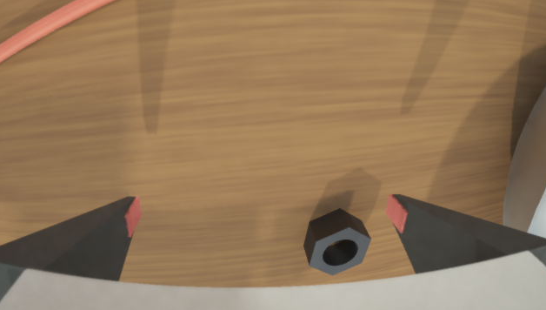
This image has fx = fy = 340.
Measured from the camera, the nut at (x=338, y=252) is 15 cm away.
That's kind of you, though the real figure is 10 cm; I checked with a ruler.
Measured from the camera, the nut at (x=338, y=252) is 10 cm away.
